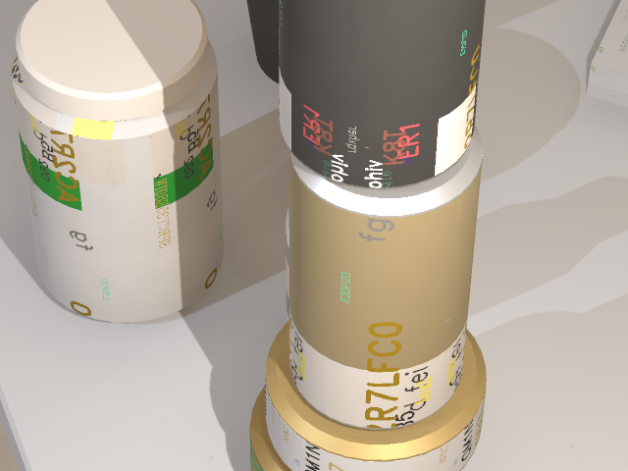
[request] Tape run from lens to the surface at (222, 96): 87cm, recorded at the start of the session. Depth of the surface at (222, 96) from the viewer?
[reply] 87cm
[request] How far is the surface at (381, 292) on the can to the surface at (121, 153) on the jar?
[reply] 13.5cm
